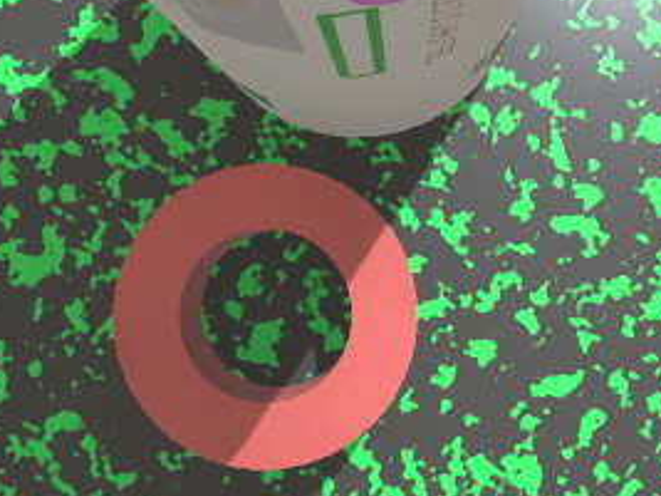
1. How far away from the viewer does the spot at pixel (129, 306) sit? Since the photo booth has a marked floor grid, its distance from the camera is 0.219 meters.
0.219 meters
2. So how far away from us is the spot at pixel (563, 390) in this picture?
About 0.234 meters
